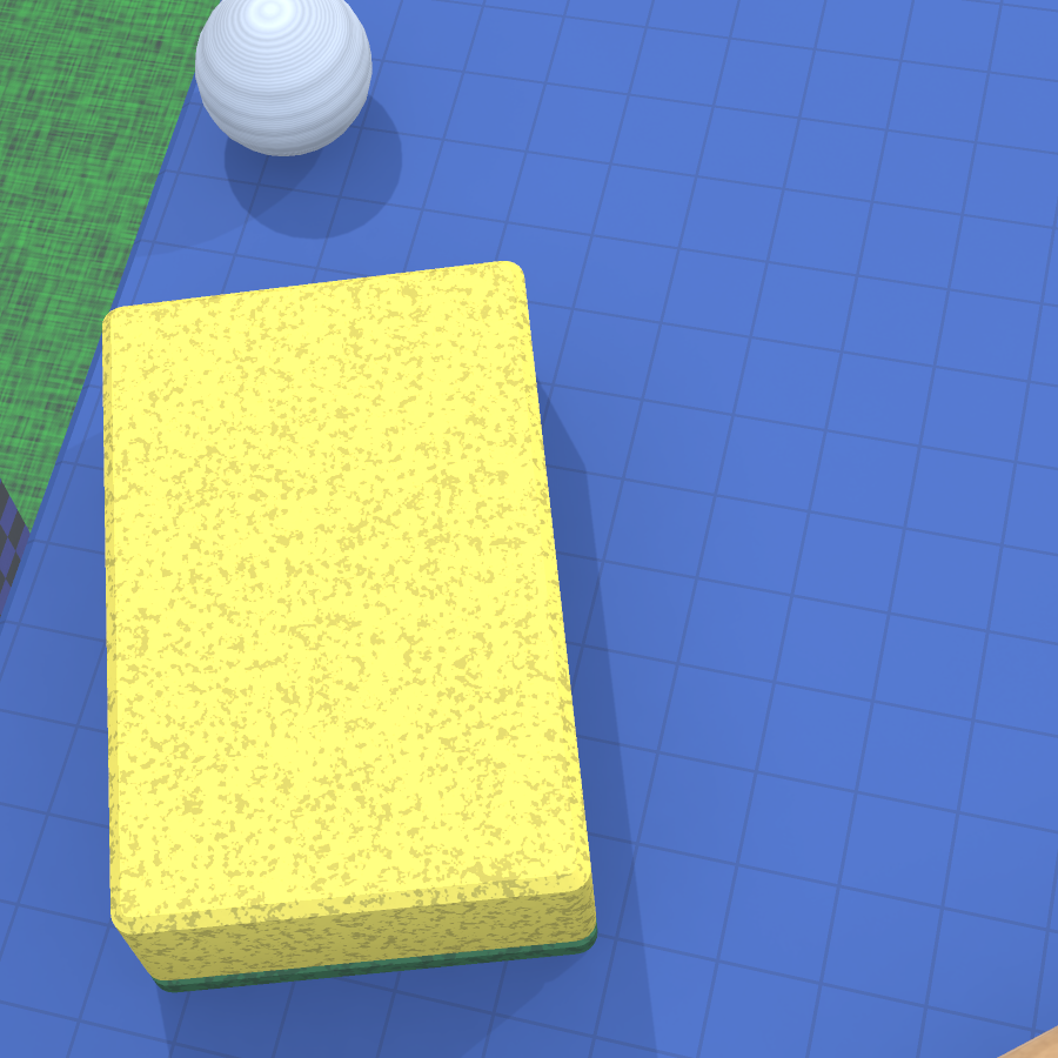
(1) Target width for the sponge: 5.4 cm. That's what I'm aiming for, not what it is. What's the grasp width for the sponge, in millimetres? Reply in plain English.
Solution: Probably around 72 millimetres.
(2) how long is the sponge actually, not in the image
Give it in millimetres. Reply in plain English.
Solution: Roughly 115 millimetres.
